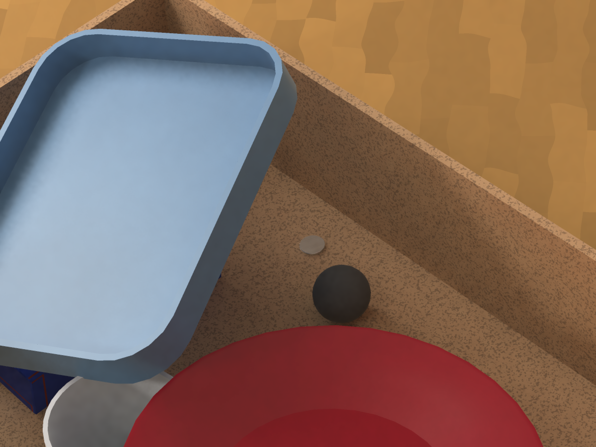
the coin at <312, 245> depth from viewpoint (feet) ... 5.1
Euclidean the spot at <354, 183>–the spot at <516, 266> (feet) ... 0.5
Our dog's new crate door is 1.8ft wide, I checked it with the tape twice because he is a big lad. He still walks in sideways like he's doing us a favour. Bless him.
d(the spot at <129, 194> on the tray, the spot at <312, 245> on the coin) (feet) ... 0.6
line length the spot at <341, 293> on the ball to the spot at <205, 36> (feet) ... 0.6
